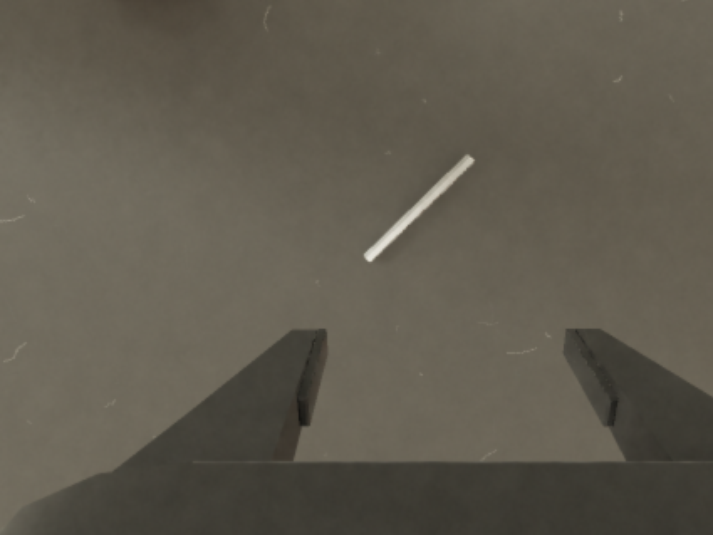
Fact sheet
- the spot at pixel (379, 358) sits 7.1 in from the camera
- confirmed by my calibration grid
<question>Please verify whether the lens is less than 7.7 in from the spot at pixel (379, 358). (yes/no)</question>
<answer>yes</answer>
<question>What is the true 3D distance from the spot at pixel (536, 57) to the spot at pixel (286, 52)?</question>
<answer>3 in</answer>
